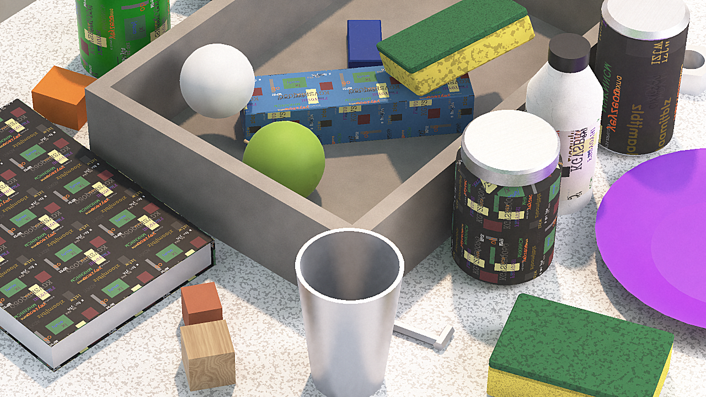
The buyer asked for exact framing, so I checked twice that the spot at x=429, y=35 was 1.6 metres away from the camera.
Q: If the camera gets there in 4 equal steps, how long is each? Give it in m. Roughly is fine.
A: It works out to 0.4 metres.
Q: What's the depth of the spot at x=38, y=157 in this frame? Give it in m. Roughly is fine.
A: Depth: 1.6 metres.
